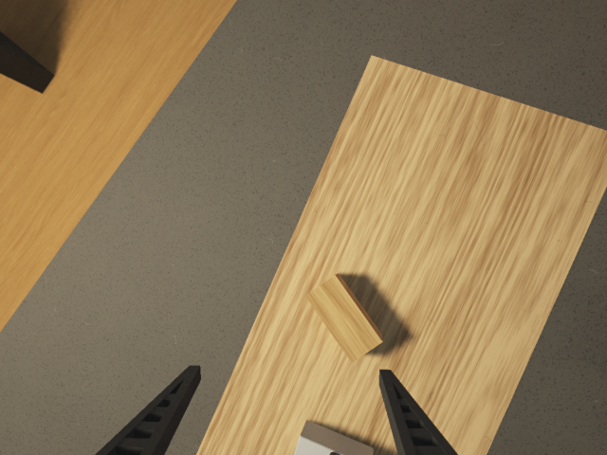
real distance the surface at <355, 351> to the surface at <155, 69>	136.2 centimeters
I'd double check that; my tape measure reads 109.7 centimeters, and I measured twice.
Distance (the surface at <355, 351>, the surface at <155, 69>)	109.7 centimeters
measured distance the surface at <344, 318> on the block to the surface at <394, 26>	24.5 centimeters
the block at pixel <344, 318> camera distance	27.2 centimeters
